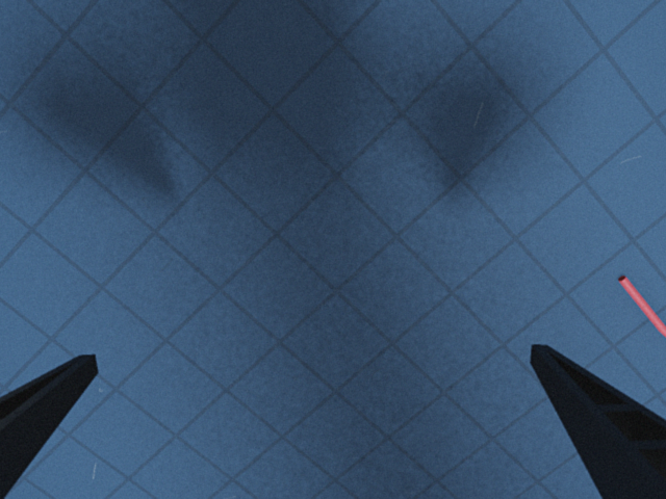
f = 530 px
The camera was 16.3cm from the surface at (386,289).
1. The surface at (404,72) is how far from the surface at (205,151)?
5.9cm
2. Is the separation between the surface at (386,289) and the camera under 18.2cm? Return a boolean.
true
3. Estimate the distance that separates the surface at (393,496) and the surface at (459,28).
15.4cm
